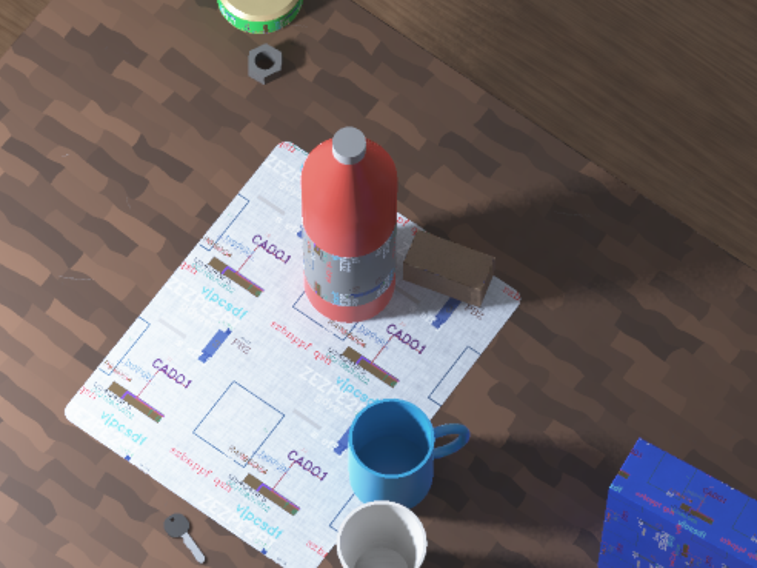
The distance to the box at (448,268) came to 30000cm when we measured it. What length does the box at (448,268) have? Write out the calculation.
30000cm can't be right, so I'll go by the picture.
Depth ≈ 418.3 cm
Edge pixels: (408, 253), (488, 282)
Apparent size = √((488 − 408)² + (282 − 253)²) = 85 px
Focal length ≈ 4410 px
True size = depth × apparent size / focal length = 418.3 × 85 / 4410 = 8.1 cm
